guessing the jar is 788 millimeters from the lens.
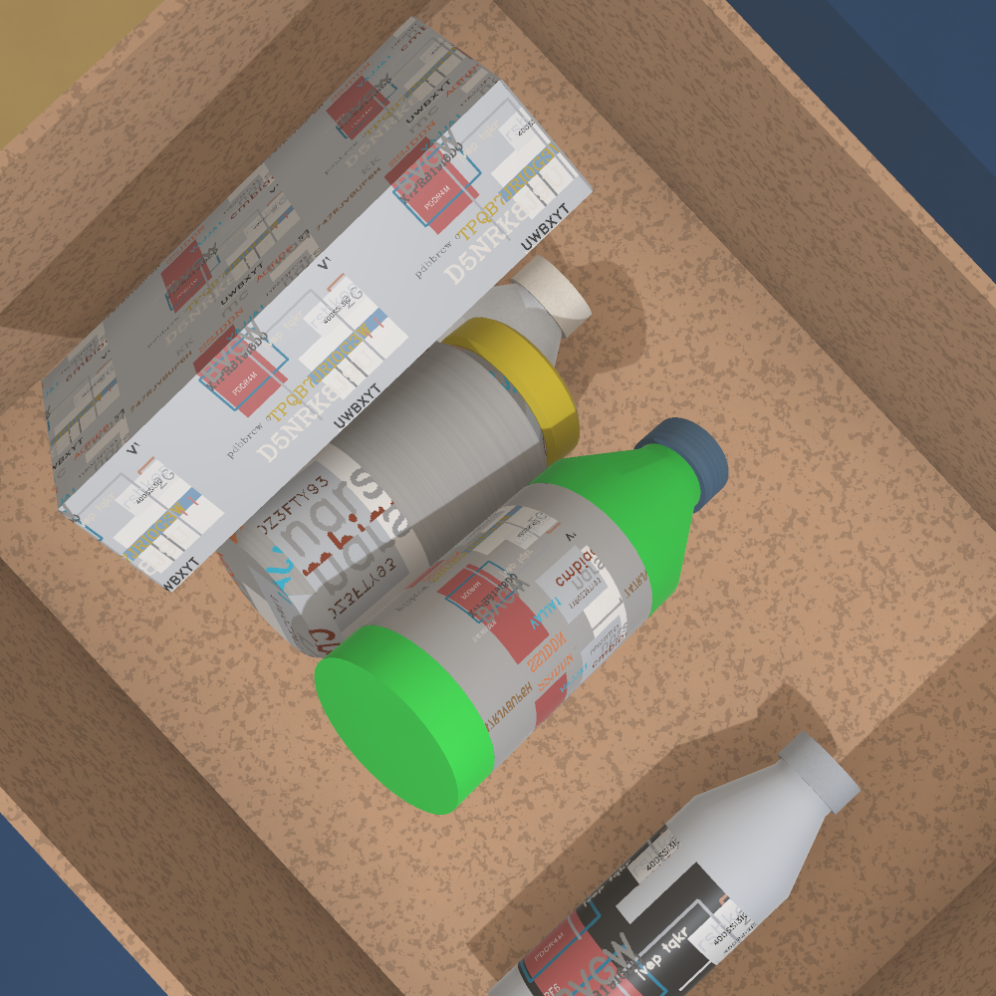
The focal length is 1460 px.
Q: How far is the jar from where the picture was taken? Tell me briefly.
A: 436 millimeters from the camera.
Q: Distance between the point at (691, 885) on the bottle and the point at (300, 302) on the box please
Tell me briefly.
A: Looks like 257 millimeters.
